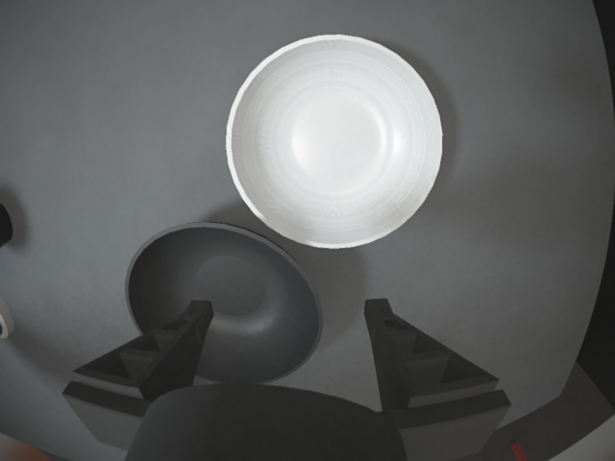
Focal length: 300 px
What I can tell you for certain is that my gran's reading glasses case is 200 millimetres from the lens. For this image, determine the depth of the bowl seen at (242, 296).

Around 238 millimetres

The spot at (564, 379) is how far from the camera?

Around 333 millimetres

